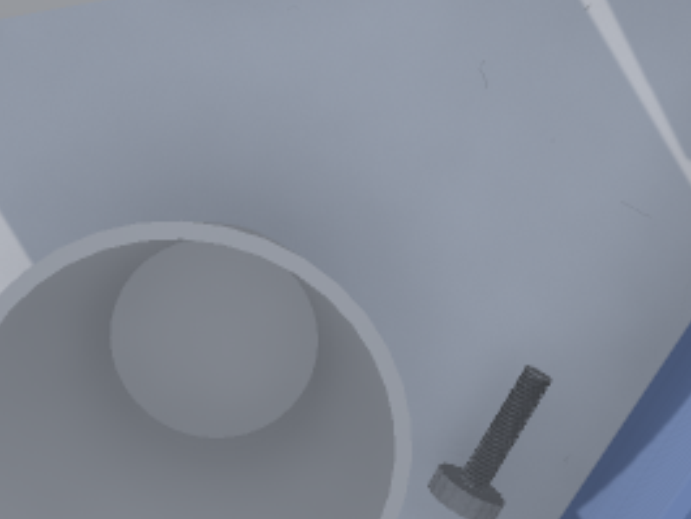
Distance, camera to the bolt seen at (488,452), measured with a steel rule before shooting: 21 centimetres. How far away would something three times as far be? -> 63 centimetres.
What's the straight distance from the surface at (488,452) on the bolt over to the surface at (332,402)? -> 4 centimetres.
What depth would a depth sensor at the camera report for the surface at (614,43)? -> 21 centimetres.
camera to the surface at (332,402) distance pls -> 19 centimetres.
